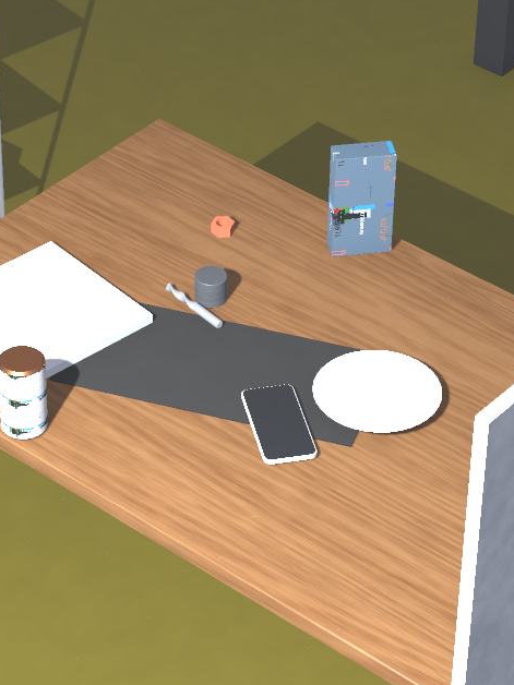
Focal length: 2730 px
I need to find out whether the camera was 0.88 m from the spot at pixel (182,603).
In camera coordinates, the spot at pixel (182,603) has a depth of 4.61 m.
